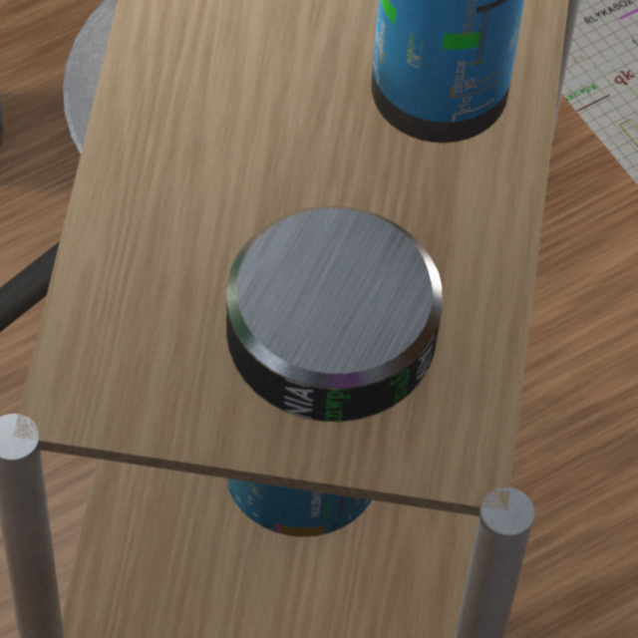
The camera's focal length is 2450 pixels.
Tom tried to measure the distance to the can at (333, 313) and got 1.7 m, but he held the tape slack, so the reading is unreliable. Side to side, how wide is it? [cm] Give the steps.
Depth ≈ 96.0 cm
Edges: (226, 313), (440, 313)
Apparent size = 440 - 226 = 214 px
Real size = depth × apparent size / focal length = 96.0 × 214 / 2450 = 8.4 cm
